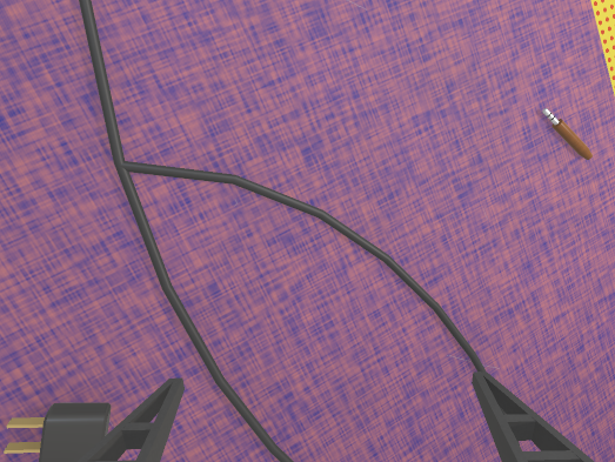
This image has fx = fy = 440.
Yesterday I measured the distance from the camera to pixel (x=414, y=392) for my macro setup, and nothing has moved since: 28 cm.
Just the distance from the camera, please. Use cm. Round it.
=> 28 cm
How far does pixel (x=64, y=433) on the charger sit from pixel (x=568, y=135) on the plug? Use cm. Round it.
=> 32 cm
